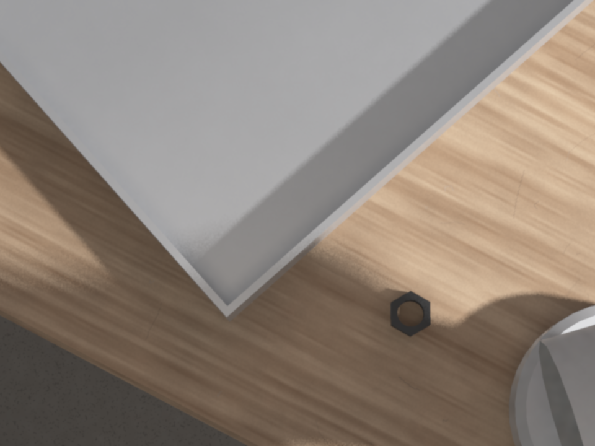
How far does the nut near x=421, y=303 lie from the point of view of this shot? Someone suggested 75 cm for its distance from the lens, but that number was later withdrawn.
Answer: Close to 85.6 cm.
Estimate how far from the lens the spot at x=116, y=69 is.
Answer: The camera is 87.4 cm from the spot at x=116, y=69.
